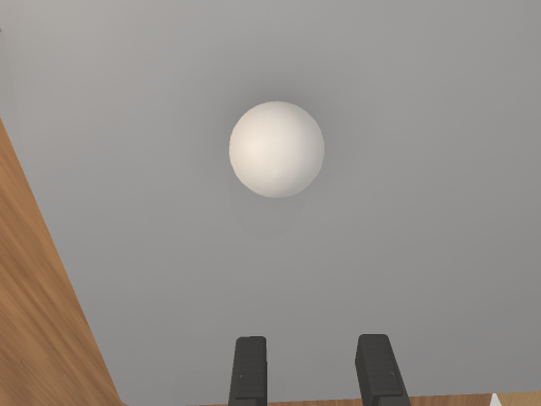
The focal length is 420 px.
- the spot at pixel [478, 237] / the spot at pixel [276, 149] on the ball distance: 169 millimetres.
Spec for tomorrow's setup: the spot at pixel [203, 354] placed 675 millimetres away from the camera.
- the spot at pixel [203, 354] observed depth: 342 millimetres.
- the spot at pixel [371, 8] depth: 193 millimetres.
